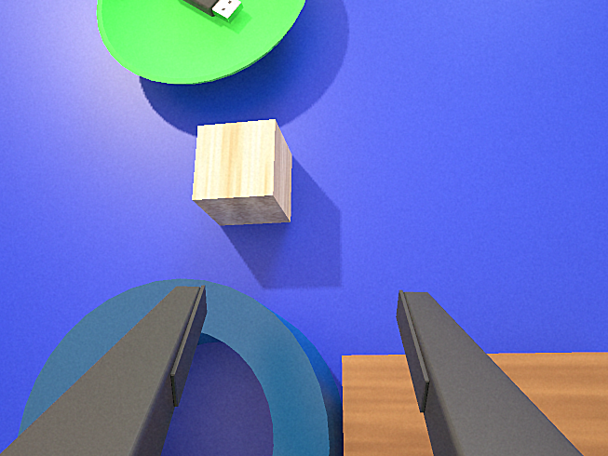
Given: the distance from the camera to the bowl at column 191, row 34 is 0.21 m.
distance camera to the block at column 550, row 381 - 0.12 m
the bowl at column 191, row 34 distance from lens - 0.21 m
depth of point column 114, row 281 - 0.19 m
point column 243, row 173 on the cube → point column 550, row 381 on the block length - 0.1 m
